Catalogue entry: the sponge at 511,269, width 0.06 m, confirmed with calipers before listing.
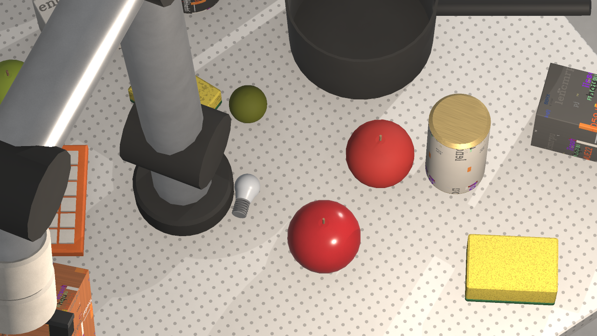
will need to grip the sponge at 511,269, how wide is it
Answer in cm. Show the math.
Real span = 6.0 cm (from the question)
No estimate is needed, so the answer is 6.0 cm.
